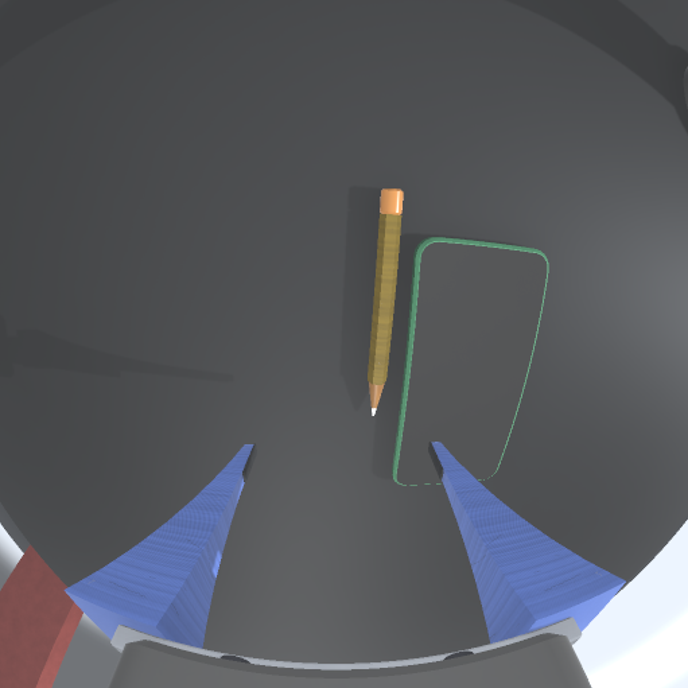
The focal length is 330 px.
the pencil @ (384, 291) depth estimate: 15 cm
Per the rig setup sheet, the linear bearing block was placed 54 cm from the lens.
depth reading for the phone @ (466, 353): 16 cm
